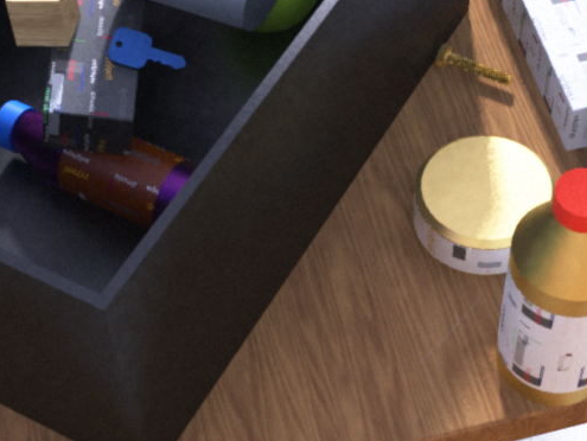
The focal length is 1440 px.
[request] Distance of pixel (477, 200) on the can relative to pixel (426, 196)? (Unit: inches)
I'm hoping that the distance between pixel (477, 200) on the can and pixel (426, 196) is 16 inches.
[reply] 1.2 inches
